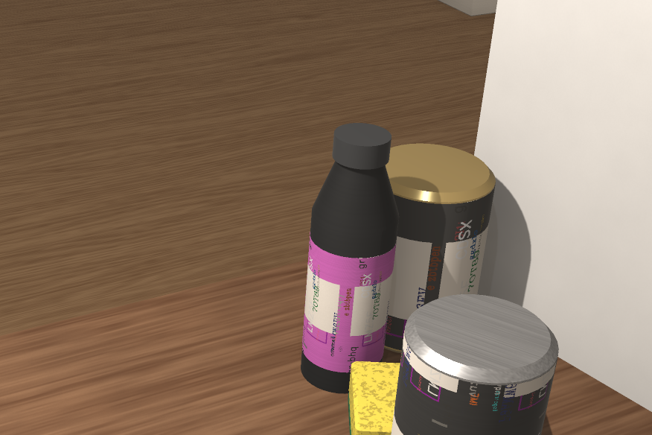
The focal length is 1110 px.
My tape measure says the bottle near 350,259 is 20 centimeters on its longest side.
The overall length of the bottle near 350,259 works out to 20 centimeters.
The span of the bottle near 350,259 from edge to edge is 6 centimeters.
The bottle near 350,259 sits 76 centimeters from the camera.
